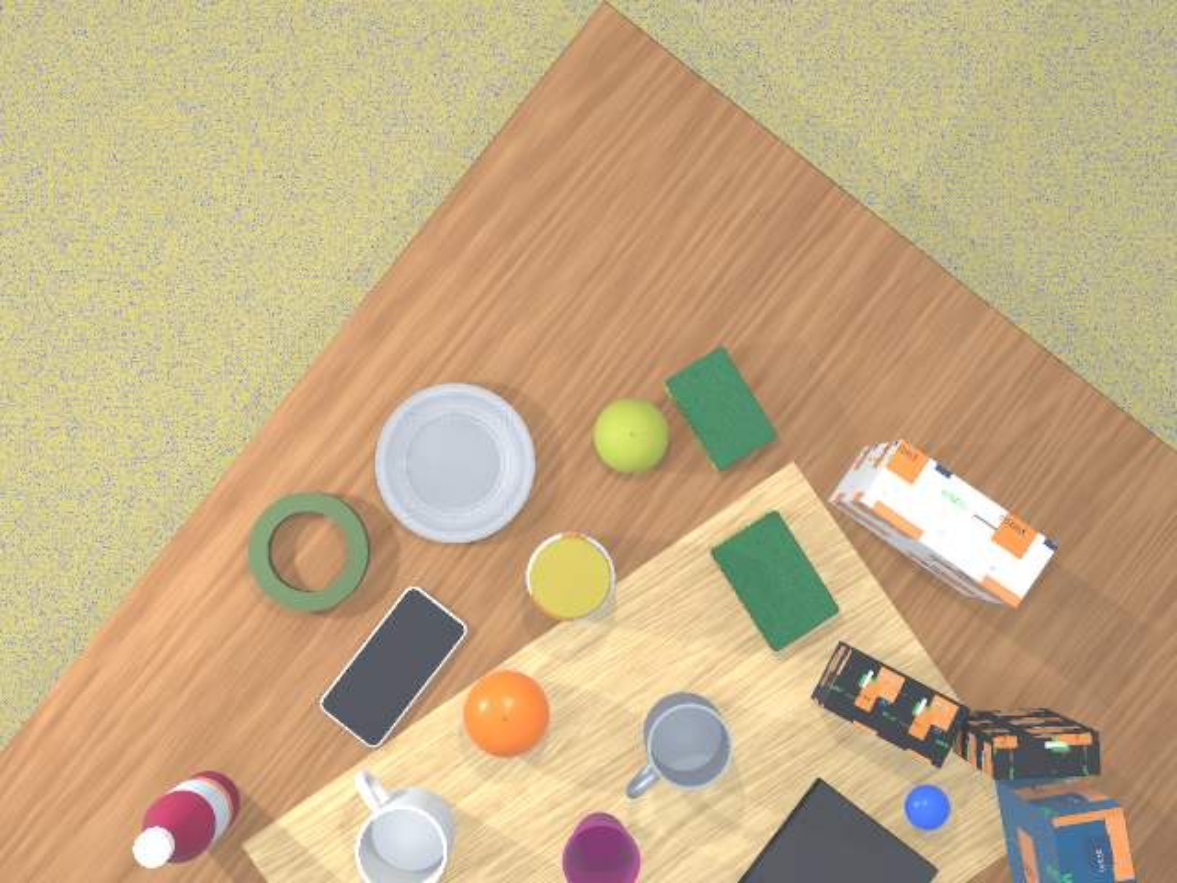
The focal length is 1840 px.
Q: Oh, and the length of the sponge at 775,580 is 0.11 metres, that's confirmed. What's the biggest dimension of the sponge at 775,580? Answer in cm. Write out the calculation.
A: True size ≈ 11.0 cm (as stated)
There's nothing to calculate: the length is 11.0 cm.
